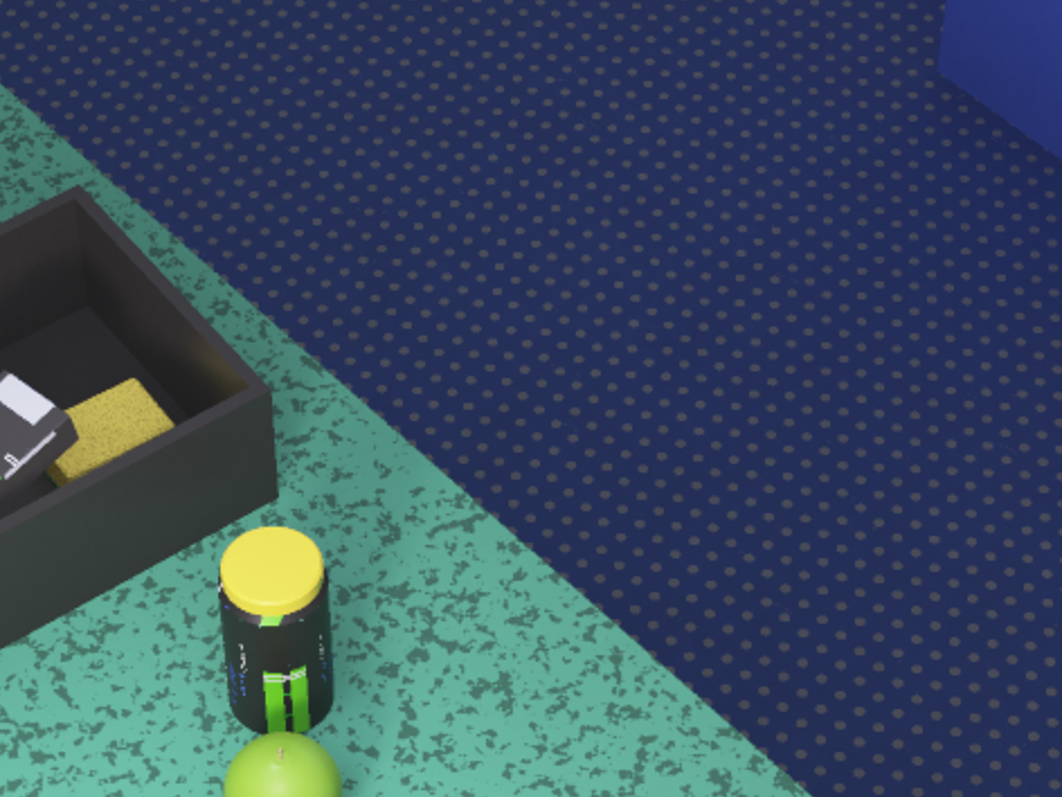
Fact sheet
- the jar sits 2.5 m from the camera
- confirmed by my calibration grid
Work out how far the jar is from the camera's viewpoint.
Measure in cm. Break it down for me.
Distance ≈ 250.0 cm (your figure)
So the depth is 250.0 cm.
